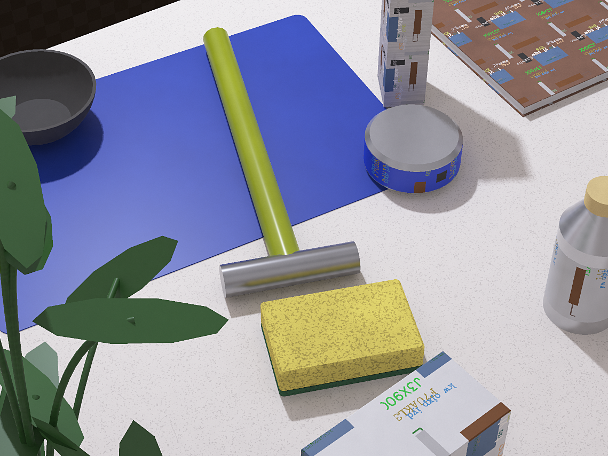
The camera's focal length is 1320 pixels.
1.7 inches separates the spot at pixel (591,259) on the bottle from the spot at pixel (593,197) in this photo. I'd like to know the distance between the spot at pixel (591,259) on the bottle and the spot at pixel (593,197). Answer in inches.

1.7 inches

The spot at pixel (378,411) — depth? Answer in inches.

31.7 inches

